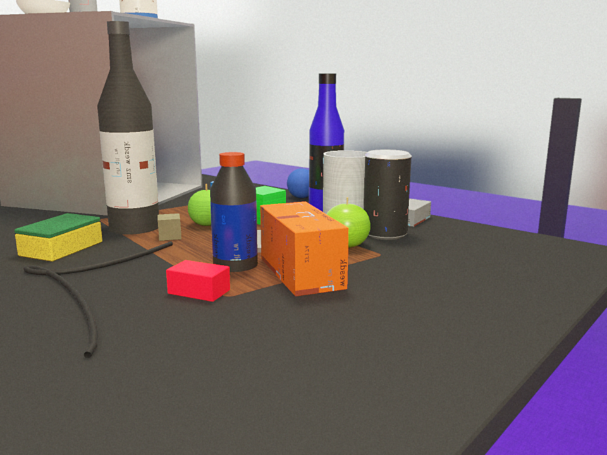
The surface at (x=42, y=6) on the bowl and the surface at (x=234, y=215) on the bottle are 57.5 cm apart.
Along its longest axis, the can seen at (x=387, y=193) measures 12.7 cm.
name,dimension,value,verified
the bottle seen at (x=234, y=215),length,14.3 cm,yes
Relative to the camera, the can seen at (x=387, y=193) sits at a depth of 79.2 cm.
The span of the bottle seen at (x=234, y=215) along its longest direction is 14.3 cm.
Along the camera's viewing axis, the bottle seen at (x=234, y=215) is 66.4 cm out.
